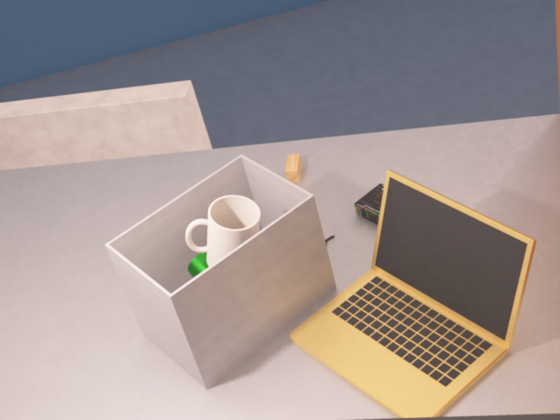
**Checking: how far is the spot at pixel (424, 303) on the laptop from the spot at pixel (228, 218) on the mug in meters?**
0.36 m.

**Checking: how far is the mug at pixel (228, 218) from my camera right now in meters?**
1.66 m.

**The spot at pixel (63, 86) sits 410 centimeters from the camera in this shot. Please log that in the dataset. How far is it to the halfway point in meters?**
2.05 m.

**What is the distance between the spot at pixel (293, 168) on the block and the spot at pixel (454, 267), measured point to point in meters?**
0.51 m.

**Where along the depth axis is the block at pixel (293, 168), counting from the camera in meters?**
2 m.

